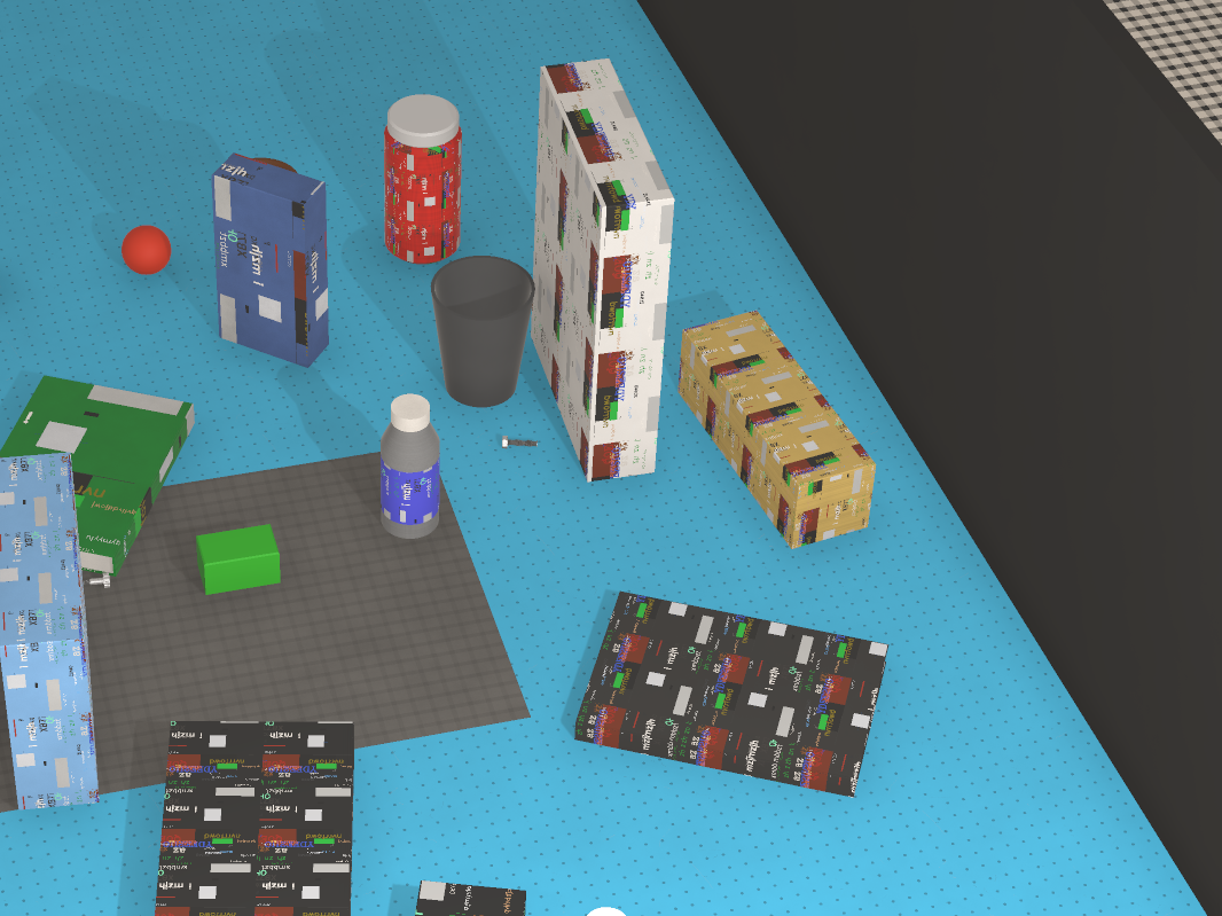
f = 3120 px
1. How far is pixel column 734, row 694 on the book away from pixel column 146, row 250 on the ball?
69 cm.
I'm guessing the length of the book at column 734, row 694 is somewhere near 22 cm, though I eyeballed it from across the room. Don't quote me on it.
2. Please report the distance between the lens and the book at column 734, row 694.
231 cm.
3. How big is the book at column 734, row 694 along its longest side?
21 cm.
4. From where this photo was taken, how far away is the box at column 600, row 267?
236 cm.
